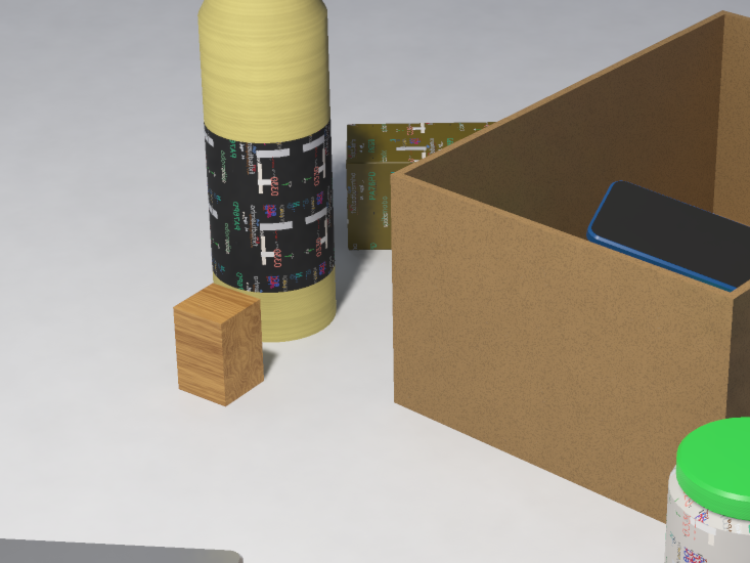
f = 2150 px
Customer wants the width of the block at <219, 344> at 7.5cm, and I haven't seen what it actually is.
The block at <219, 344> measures 5.7cm across.
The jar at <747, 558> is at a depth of 111.9cm.
